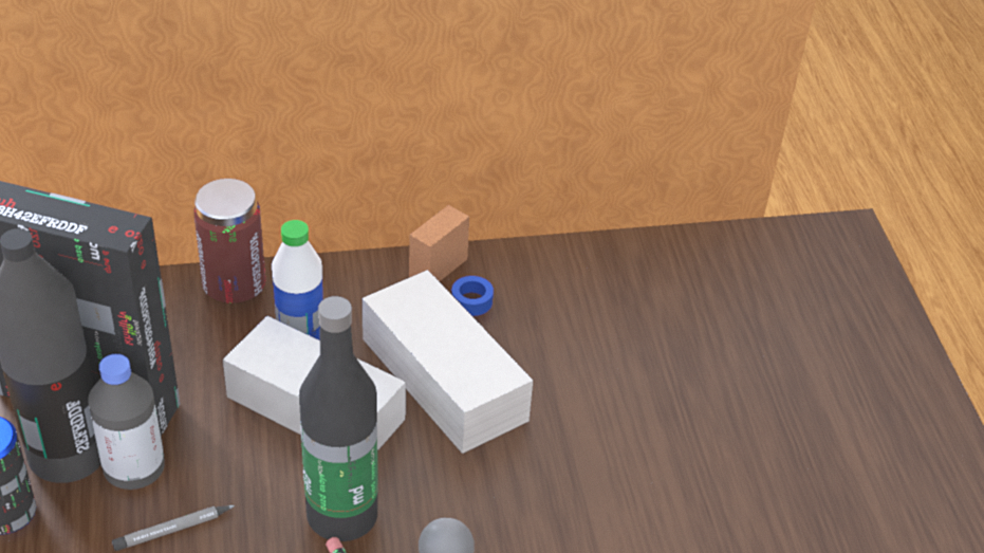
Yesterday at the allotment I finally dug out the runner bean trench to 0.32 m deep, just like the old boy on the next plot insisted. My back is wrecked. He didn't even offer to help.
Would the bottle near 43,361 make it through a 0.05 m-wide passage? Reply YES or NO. NO.
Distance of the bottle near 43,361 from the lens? About 1.5 m from the camera.
